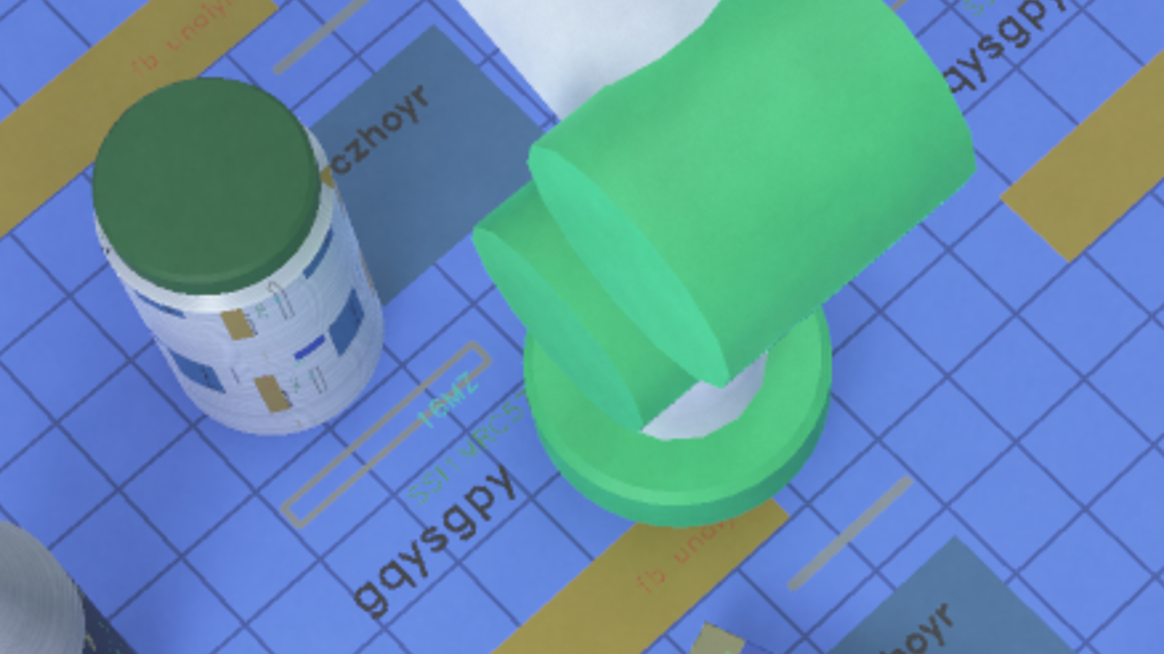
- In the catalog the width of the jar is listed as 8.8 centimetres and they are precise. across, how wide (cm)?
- 8.8 centimetres
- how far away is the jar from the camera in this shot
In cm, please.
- 110 centimetres
